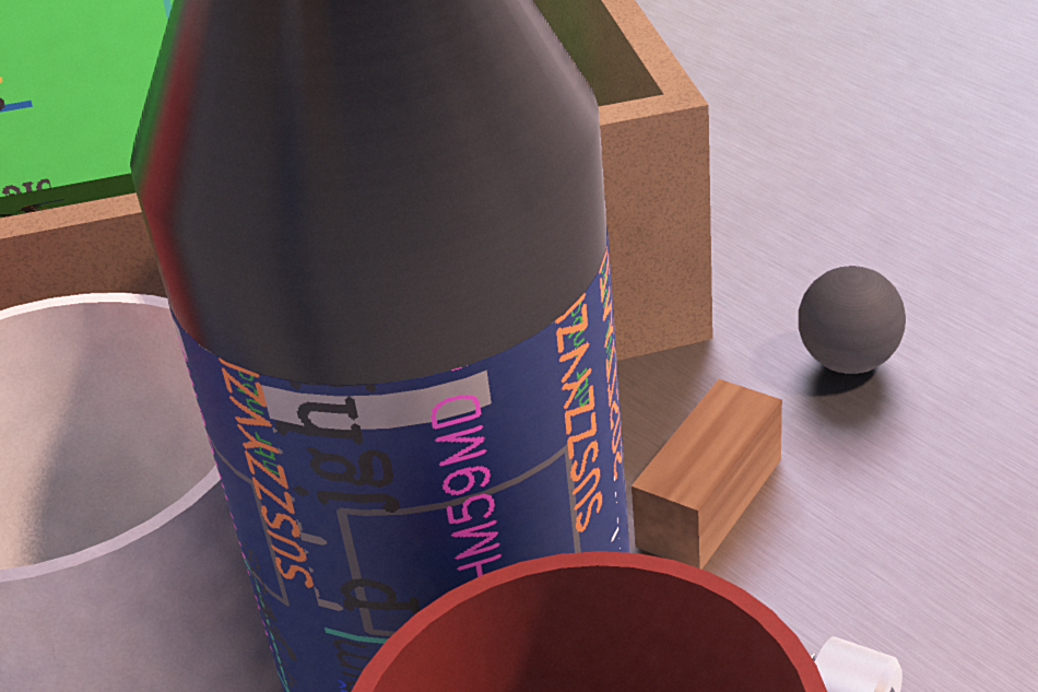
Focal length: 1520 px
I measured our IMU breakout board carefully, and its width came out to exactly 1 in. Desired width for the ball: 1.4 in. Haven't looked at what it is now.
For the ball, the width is 1.1 in.
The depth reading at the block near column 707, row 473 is 14 in.
